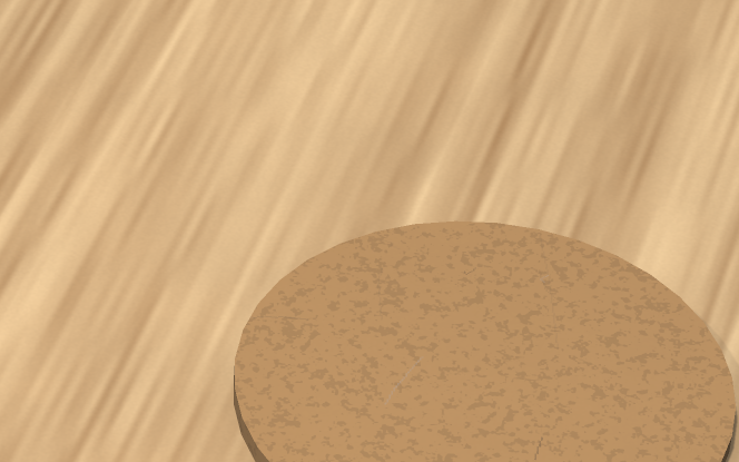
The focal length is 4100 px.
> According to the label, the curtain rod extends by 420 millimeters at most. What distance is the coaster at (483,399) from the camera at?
I'd say 738 millimeters.
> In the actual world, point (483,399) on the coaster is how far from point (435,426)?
It's about 12 millimeters.
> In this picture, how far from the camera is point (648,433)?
The camera is 734 millimeters from point (648,433).
